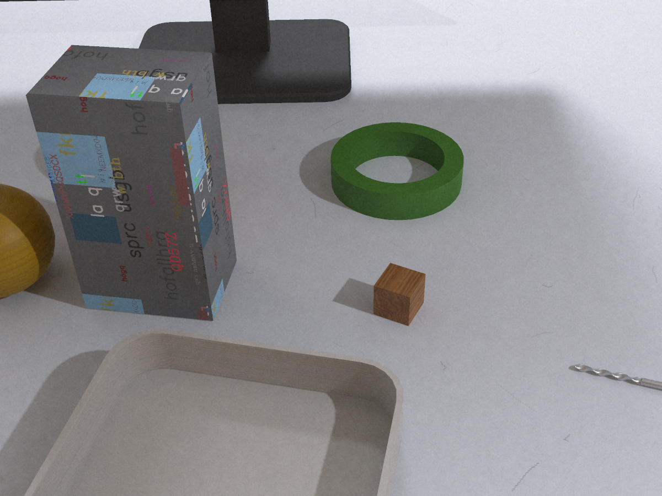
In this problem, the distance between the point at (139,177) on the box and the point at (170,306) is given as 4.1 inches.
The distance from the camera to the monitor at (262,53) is 33.3 inches.
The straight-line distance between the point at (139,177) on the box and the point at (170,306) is 4.1 inches.
